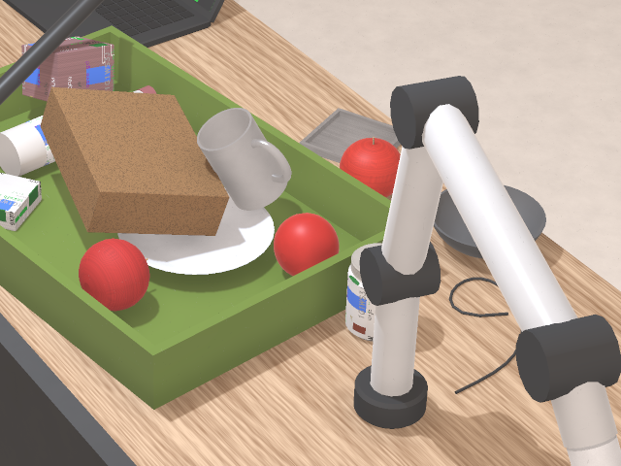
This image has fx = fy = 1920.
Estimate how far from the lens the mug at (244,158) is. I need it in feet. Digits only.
7.5

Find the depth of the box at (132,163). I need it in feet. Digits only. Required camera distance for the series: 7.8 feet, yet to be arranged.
7.5

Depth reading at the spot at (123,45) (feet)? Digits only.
8.5

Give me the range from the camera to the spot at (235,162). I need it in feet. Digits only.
7.5

